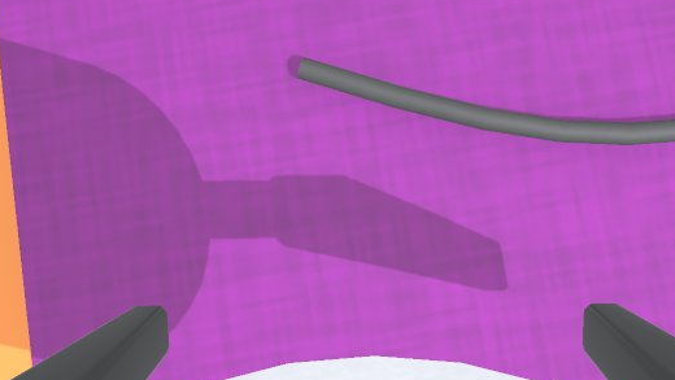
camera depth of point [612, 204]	16 centimetres
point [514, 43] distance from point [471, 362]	9 centimetres
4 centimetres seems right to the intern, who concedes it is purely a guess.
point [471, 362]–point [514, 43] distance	9 centimetres
